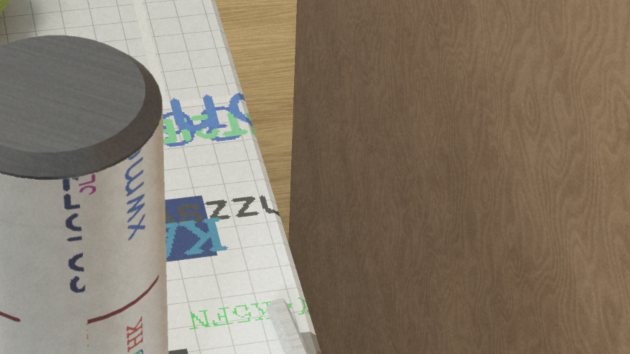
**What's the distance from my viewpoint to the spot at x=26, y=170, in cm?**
44.7 cm.

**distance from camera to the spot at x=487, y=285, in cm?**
95.8 cm.

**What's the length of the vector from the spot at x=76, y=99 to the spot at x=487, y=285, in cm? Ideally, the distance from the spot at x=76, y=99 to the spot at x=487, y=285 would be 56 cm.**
52.2 cm.

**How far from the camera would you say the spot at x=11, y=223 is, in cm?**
45.8 cm.

